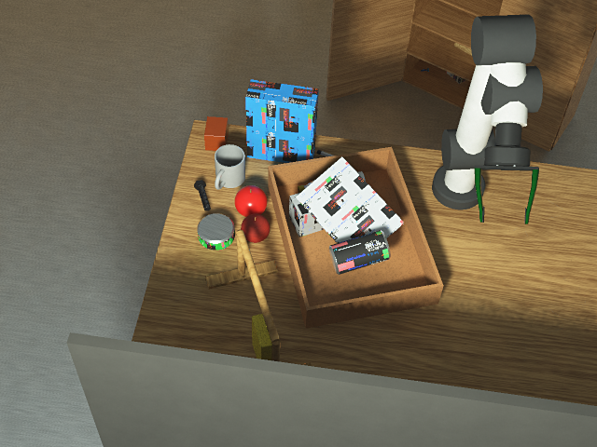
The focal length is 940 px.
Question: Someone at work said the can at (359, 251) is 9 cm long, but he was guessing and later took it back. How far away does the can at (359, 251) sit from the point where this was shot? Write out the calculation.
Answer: Real size ~ 12.1 cm
Edges: (332, 260), (387, 244)
Size in pixels = sqrt((387 - 332)**2 + (260 - 244)**2) = 57 px
Distance from the camera = focal length * real size / size in pixels = 940 * 12.1 / 57 = 199.5 cm
